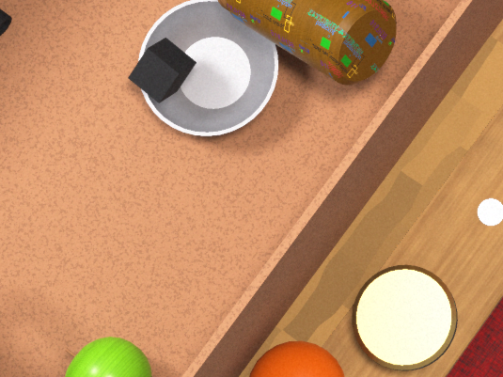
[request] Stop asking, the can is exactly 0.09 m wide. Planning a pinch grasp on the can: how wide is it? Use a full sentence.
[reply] The span of the can from edge to edge is 0.09 m.
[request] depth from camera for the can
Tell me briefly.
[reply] Measured from the camera, the can is 1.76 m away.
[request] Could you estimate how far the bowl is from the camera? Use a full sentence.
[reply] The distance from the camera to the bowl is 1.83 m.
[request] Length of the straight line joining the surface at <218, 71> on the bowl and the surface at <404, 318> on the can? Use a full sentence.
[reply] A straight line from the surface at <218, 71> on the bowl to the surface at <404, 318> on the can would be 0.28 m long.
